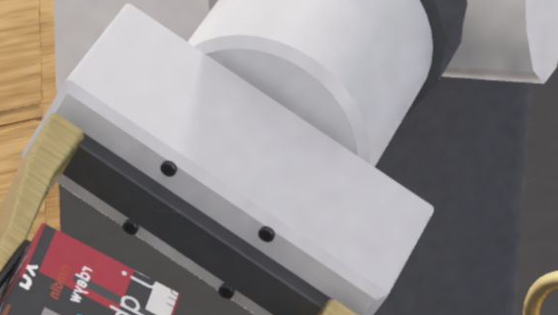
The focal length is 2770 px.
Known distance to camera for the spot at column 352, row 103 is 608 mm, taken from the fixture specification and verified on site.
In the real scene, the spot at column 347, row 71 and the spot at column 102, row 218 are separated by 2293 mm, point to point.
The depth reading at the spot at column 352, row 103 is 608 mm.
